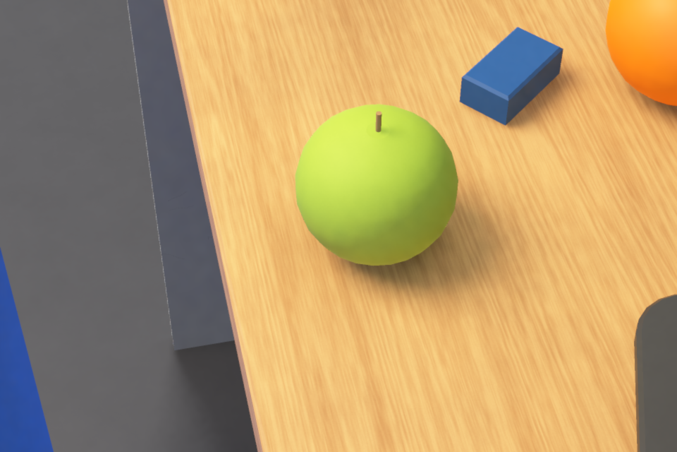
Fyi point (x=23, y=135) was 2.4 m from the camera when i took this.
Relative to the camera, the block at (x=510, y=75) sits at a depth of 0.887 m.
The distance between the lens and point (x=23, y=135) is 2.4 m.
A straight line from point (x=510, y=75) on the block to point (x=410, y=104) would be 0.067 m long.
